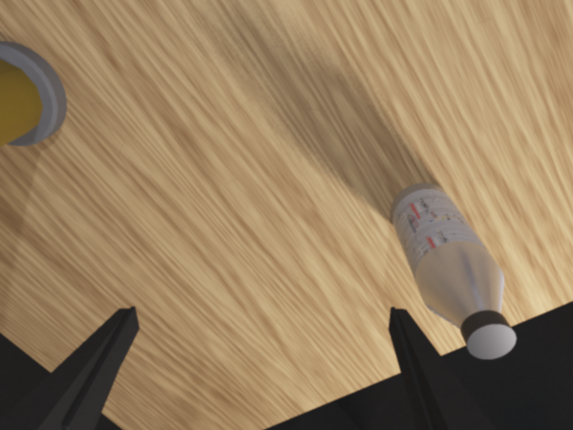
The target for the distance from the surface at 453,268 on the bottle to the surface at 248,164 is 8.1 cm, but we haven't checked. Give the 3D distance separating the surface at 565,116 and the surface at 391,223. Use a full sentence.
In the real scene, the surface at 565,116 and the surface at 391,223 are separated by 18.3 cm, point to point.
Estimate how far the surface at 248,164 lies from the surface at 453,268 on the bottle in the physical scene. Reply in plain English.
Straight-line distance, the surface at 453,268 on the bottle to the surface at 248,164: 21.1 cm.
